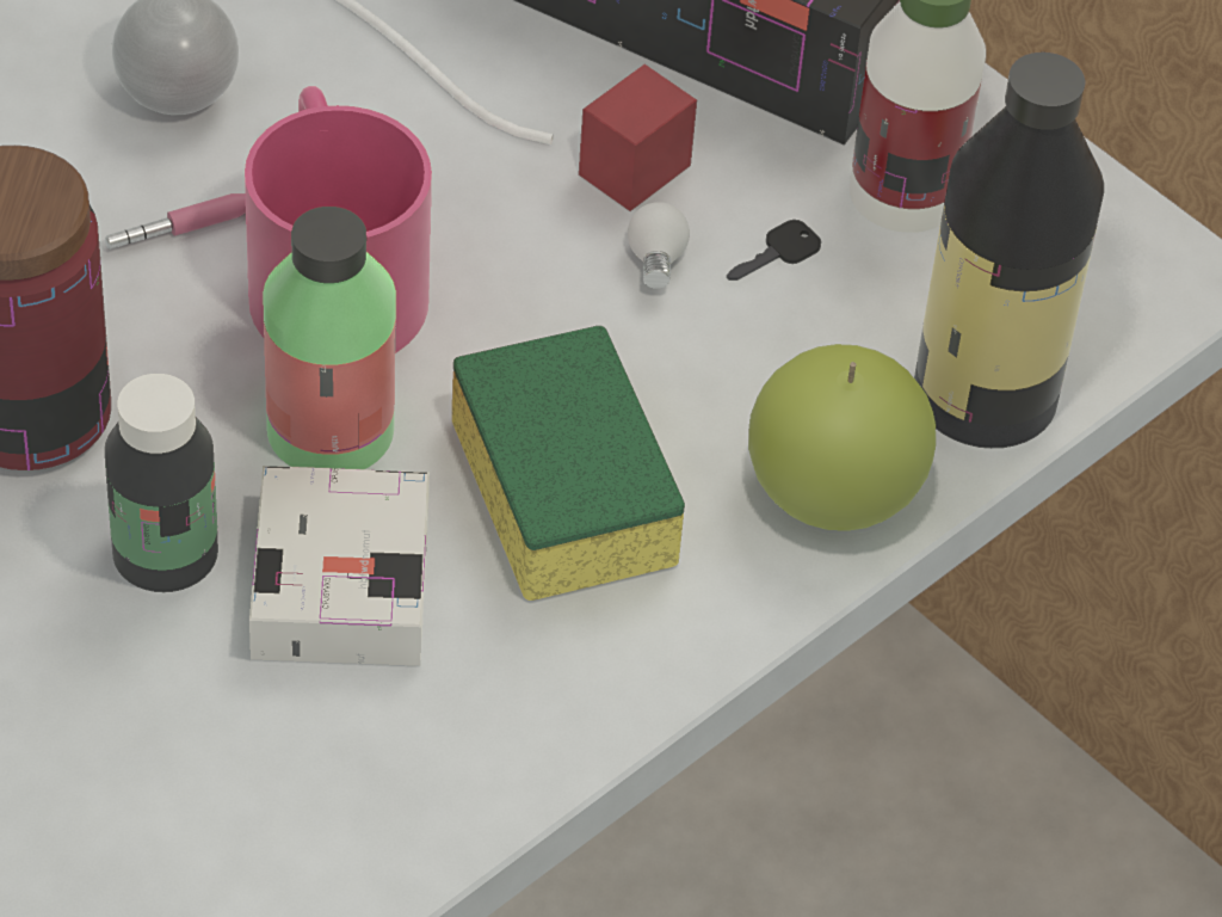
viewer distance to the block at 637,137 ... 5.4 feet
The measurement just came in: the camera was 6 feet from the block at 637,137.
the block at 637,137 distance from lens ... 6 feet
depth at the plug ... 6 feet
